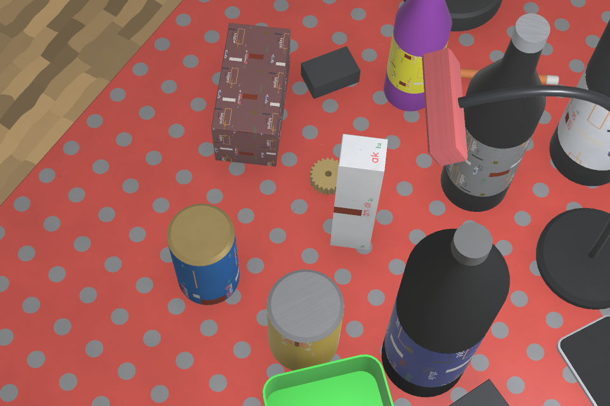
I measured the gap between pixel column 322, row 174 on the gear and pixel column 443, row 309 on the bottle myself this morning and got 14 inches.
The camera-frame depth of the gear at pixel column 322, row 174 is 46.5 inches.
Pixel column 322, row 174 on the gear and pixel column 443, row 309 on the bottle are 14 inches apart.
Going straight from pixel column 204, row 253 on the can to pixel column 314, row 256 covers 6.9 inches.
